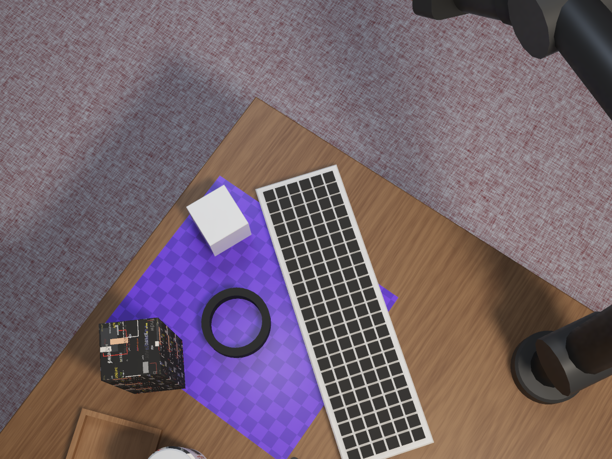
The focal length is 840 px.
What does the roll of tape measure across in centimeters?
~9.9 centimetres.
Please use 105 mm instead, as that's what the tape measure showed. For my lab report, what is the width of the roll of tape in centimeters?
10.5 centimetres.
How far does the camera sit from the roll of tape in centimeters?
~129.7 centimetres.
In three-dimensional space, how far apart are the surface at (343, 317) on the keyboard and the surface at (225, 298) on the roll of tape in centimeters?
~18.5 centimetres.
